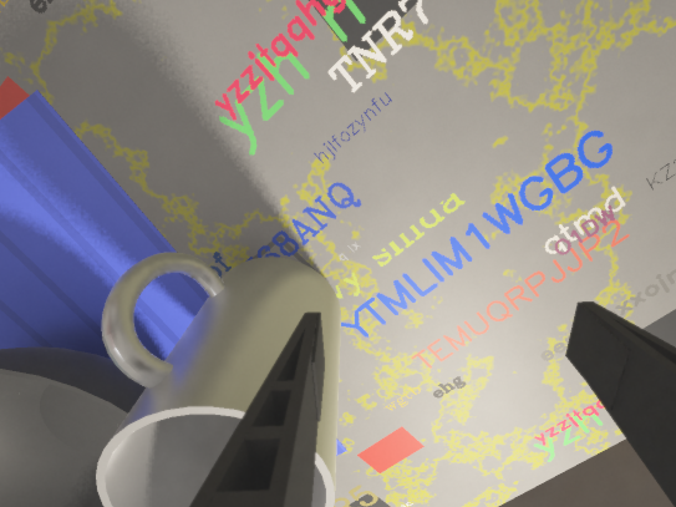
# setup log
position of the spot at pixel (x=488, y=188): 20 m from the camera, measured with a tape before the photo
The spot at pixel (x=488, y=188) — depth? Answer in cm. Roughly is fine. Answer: Roughly 20 centimeters. The 20 m figure must have the wrong number or unit.
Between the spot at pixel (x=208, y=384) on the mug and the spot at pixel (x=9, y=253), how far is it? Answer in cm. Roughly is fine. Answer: 18 centimeters
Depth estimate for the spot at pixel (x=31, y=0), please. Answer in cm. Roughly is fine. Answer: Somewhere near 17 centimeters.
